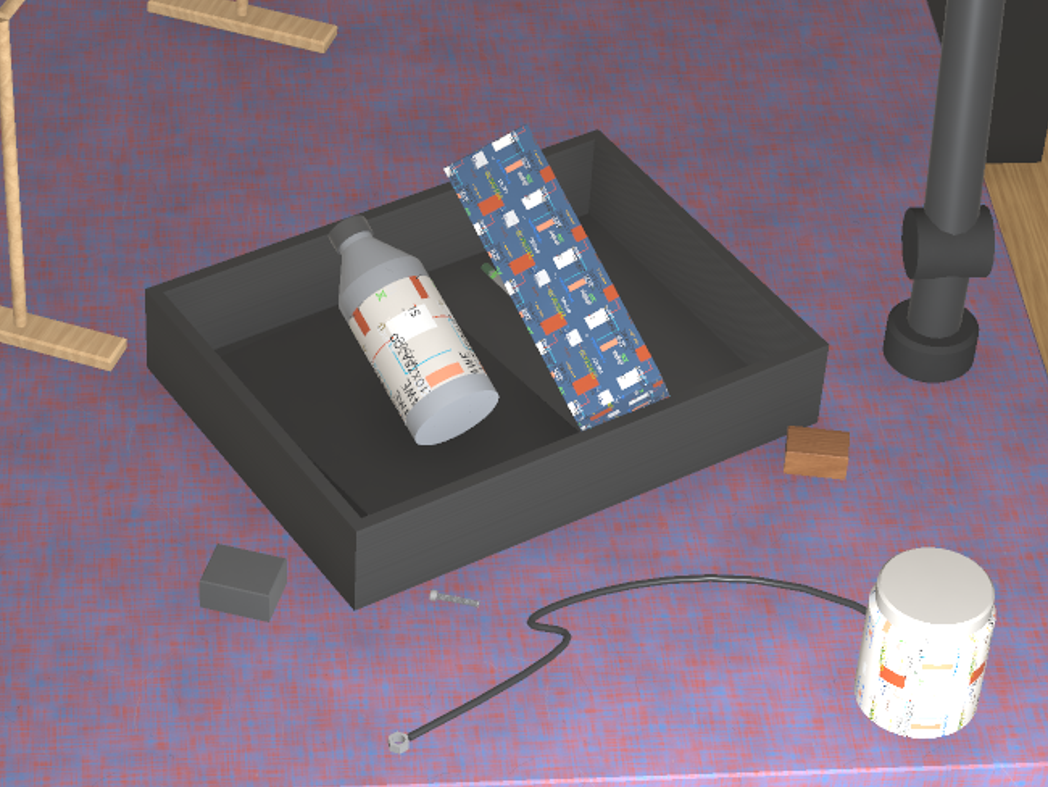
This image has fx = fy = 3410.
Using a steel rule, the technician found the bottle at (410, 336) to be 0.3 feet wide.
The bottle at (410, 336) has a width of 0.3 feet.
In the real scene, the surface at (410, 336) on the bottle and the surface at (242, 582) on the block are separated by 1 foot, point to point.
